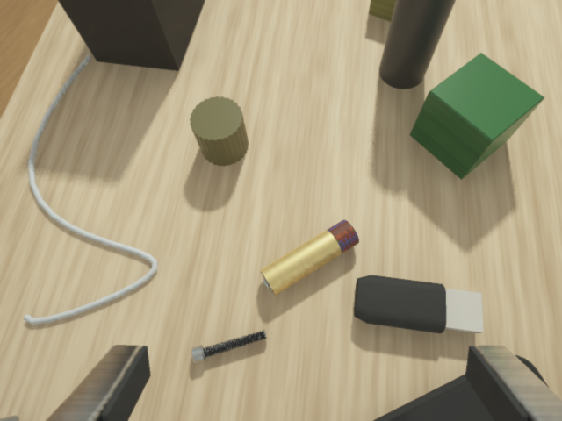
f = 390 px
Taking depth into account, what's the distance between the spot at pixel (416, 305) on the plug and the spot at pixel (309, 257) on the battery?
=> From the spot at pixel (416, 305) on the plug to the spot at pixel (309, 257) on the battery it is 5.3 centimetres.
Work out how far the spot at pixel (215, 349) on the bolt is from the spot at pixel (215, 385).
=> Between the spot at pixel (215, 349) on the bolt and the spot at pixel (215, 385), the distance is 1.6 centimetres.
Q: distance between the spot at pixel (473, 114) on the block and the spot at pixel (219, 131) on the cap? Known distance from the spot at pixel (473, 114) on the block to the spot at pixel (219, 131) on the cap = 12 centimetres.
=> The 3D distance between the spot at pixel (473, 114) on the block and the spot at pixel (219, 131) on the cap comes to 12 centimetres.
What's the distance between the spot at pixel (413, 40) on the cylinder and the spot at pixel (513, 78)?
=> Going straight from the spot at pixel (413, 40) on the cylinder to the spot at pixel (513, 78) covers 5.1 centimetres.
